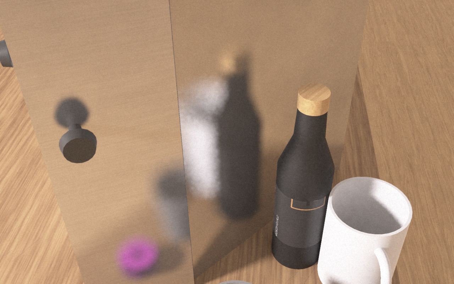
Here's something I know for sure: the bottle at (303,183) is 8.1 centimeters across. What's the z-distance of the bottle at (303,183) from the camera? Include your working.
True span = 8.1 cm (your figure)
Edge pixels: (276, 171), (332, 180)
Apparent span = √((332 - 276)² + (180 - 171)²) = 57 px
Focal length ≈ 510 px
Distance from the camera = focal length · true span / apparent span = 510 · 8.1 / 57 = 72.5 cm
